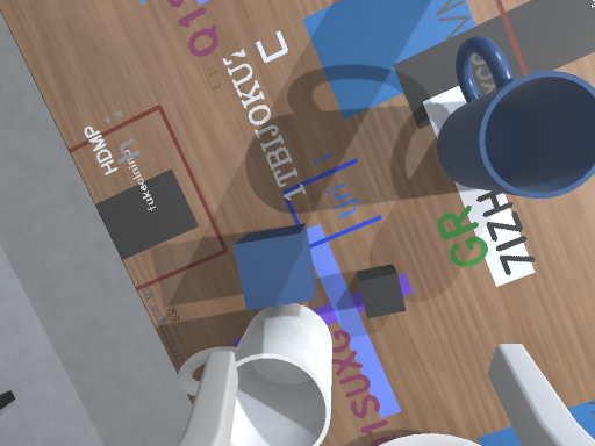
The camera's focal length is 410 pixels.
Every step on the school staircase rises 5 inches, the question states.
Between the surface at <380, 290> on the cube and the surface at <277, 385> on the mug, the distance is 5 inches.
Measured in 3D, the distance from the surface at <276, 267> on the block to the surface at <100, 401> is 53 inches.
